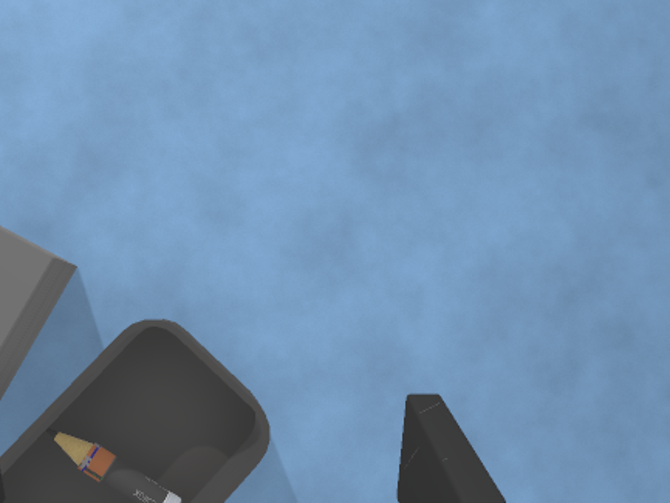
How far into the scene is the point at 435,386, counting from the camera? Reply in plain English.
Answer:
Seen from the camera, the point at 435,386 lies at a depth of 39.3 centimetres.
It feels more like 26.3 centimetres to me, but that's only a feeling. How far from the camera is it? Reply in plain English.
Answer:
The camera is separated from the point at 435,386 by 39.3 centimetres.
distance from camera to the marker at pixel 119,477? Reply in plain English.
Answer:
Seen from the camera, the marker at pixel 119,477 lies at a depth of 31.7 centimetres.
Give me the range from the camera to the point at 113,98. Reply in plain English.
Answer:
The point at 113,98 is at a depth of 36.4 centimetres.
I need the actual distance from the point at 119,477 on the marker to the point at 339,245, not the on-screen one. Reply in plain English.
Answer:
A string stretched from the point at 119,477 on the marker to the point at 339,245 would measure 21 centimetres.
